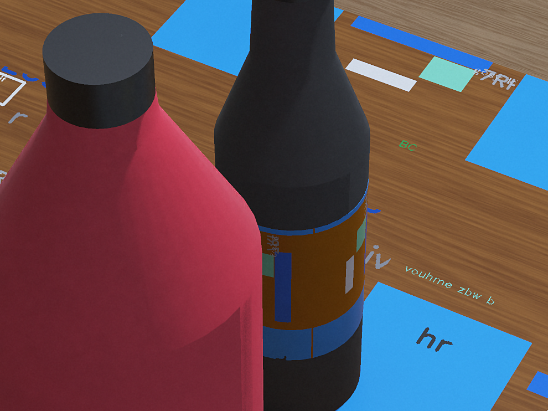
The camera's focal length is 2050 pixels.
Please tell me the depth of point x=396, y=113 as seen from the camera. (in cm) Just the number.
100
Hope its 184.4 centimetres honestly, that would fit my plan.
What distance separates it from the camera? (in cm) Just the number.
100
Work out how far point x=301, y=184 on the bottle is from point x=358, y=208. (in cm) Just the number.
3.8
